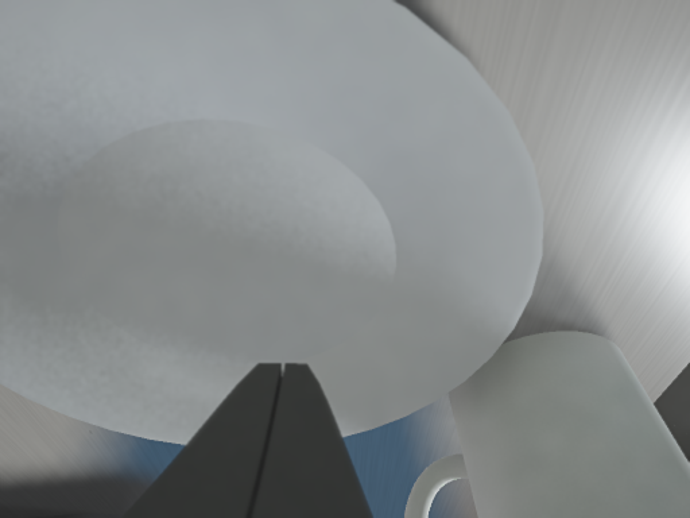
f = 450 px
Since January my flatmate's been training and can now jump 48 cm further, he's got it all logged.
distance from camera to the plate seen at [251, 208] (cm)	13
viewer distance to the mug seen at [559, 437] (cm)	15
